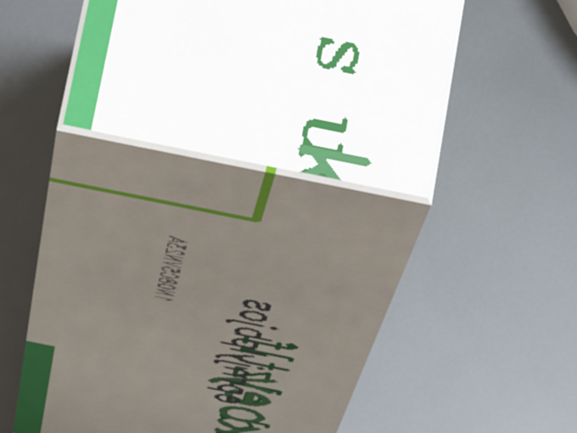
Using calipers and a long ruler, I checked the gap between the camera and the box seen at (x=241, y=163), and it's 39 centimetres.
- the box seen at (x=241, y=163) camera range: 39 centimetres
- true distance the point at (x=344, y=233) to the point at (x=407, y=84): 2 centimetres
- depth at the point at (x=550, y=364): 52 centimetres
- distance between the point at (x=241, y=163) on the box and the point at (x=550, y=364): 14 centimetres
